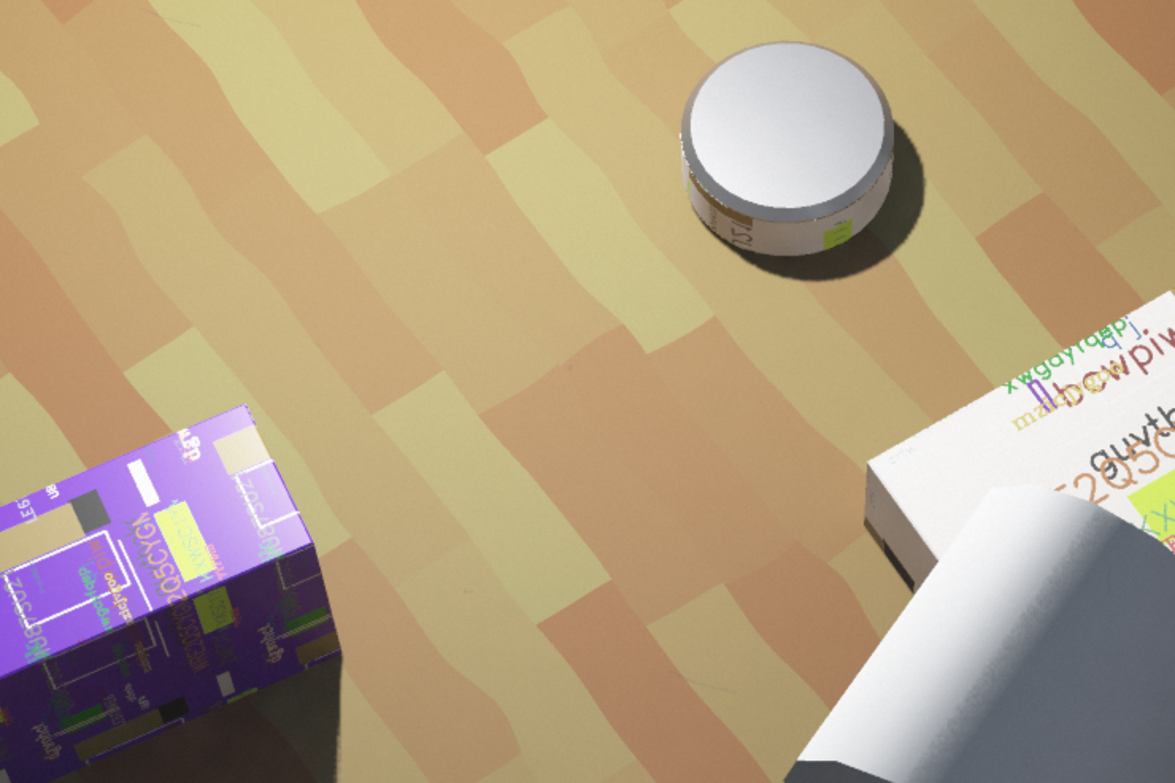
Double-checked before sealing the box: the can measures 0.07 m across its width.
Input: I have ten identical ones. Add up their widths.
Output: It works out to 0.7 m.
